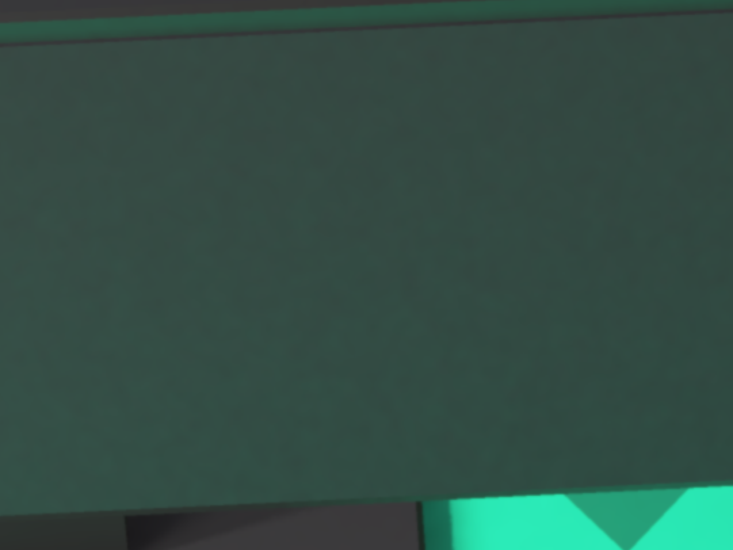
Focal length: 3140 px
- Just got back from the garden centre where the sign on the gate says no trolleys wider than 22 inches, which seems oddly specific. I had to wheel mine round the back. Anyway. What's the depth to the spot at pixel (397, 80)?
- 16.6 inches, roughly.
